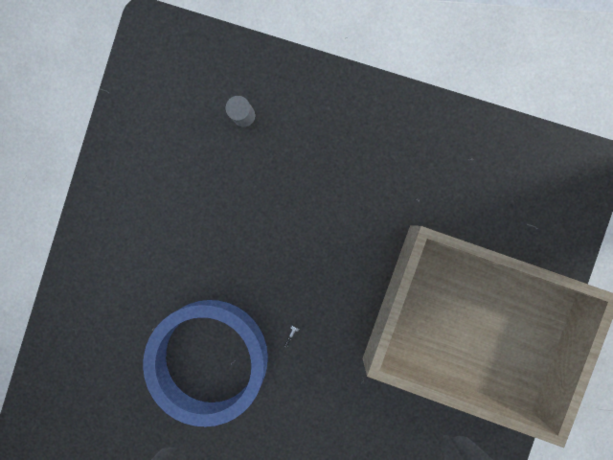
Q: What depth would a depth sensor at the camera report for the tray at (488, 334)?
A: 370 millimeters.
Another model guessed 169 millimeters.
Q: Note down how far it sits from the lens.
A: 370 millimeters.
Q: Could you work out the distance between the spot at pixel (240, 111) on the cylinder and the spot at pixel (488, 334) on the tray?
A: 263 millimeters.
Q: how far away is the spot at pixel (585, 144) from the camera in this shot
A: 367 millimeters.
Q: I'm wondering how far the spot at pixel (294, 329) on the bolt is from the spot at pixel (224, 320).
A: 57 millimeters.
